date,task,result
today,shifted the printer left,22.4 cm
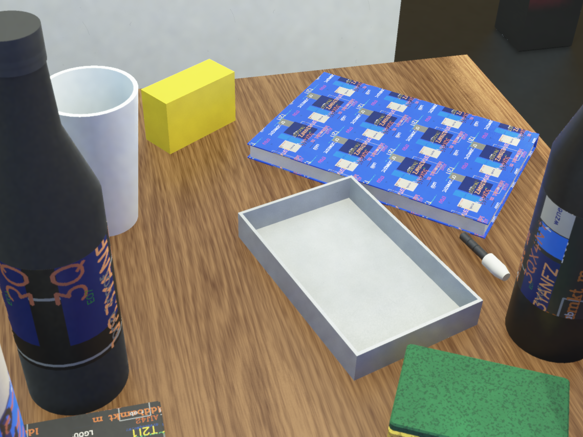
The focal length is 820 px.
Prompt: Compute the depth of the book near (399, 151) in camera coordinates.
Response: 67.4 cm

